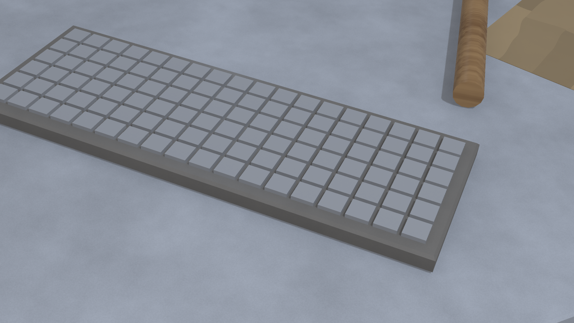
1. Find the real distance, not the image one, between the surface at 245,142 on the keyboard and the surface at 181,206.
around 6.8 cm
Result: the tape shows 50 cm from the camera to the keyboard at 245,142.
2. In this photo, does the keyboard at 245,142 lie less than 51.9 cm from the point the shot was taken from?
yep
